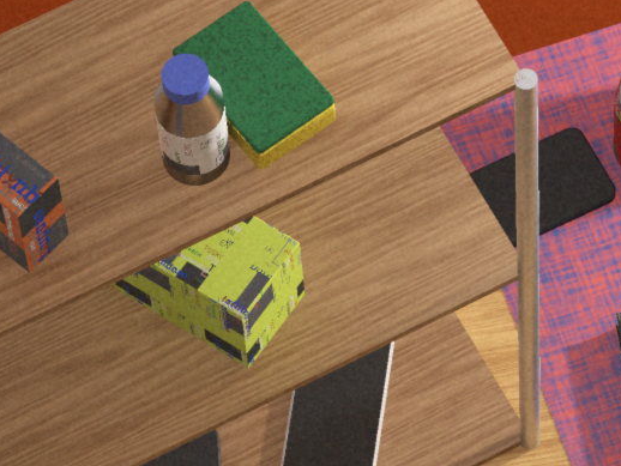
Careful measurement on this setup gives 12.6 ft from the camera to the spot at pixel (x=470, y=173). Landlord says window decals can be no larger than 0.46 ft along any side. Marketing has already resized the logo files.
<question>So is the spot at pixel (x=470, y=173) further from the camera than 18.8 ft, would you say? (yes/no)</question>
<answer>no</answer>
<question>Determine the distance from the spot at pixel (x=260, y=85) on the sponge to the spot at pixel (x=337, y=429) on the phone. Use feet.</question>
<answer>1.9</answer>
